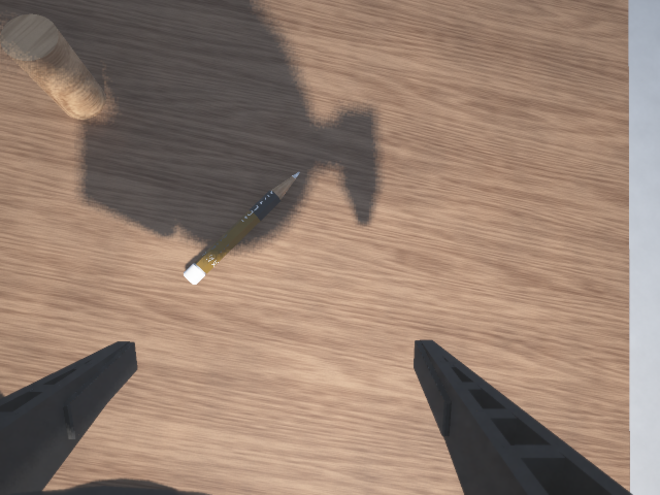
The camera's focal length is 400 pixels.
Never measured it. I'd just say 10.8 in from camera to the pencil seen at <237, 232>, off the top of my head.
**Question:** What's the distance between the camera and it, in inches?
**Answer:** 8.9 in

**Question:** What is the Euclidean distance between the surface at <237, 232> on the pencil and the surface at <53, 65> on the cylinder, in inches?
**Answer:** 4.7 in

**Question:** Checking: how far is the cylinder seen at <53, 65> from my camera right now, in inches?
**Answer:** 7.8 in

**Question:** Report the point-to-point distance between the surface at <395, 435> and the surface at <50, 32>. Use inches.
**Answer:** 10.7 in

